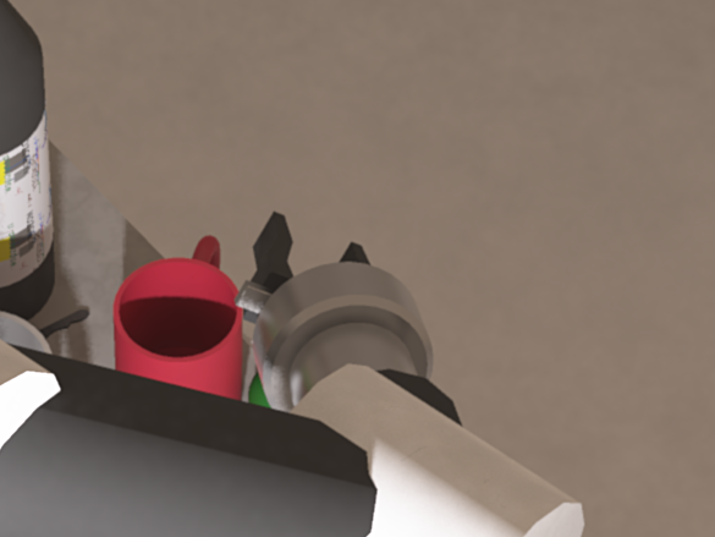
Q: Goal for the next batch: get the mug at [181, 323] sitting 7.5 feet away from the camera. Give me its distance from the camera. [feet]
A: 6.6
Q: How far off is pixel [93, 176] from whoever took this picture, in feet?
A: 10.2
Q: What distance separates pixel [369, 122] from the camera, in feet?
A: 10.4
